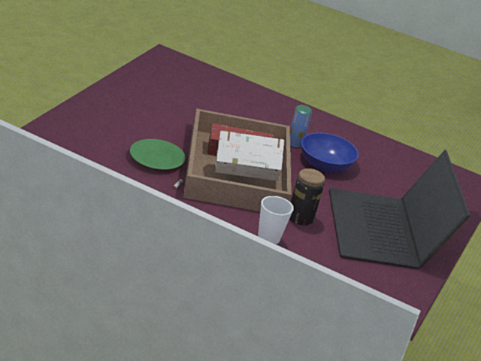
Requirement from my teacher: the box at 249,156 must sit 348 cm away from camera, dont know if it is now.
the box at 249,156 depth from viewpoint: 302 cm
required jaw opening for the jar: 7 cm
